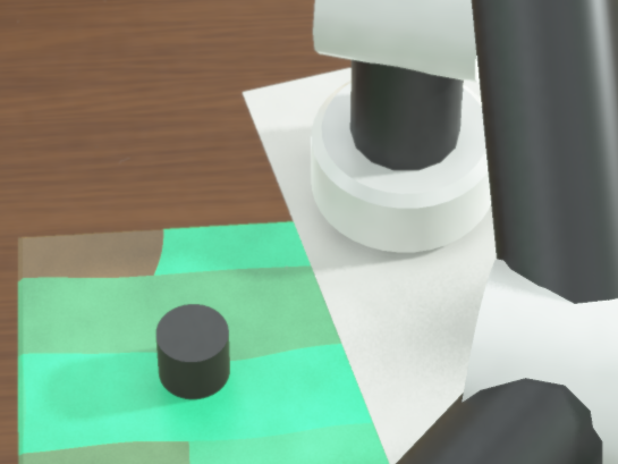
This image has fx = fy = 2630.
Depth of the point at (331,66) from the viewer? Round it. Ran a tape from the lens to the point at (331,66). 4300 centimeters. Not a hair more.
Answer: 4300 centimeters can't be right. It looks like about 235 centimeters.
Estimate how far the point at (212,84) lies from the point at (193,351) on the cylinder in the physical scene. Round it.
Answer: 137 centimeters
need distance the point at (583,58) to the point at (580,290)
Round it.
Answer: 7 centimeters
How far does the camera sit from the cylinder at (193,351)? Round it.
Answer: 98 centimeters
